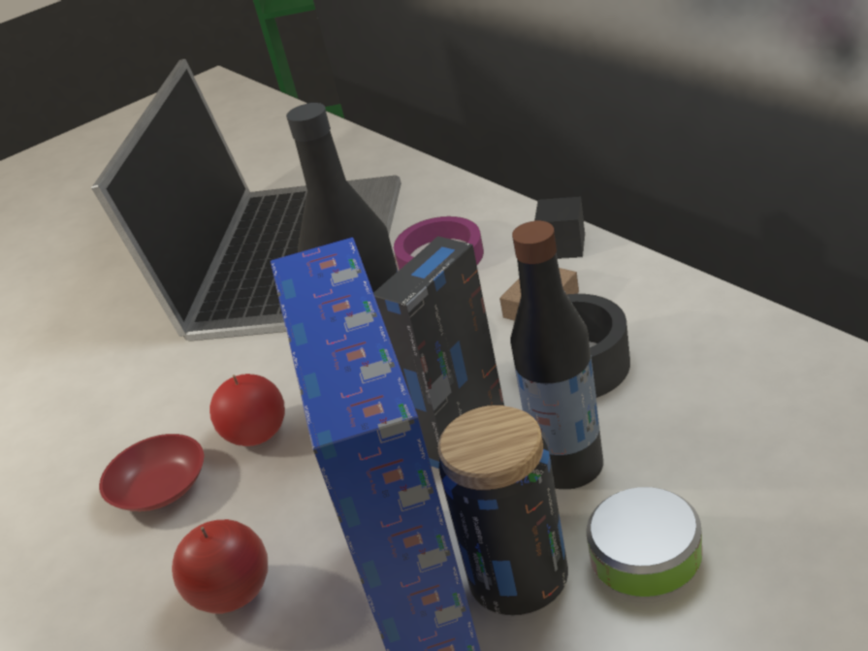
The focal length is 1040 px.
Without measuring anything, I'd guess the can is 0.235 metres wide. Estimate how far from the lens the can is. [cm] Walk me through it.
Physical size ≈ 8.2 cm
Opposite edges: (588, 545), (701, 539)
Size in the image = √((701 − 588)² + (545 − 539)²) = 113 px
Depth = focal length × physical size / size in the image = 1040 × 8.2 / 113 = 75.5 cm
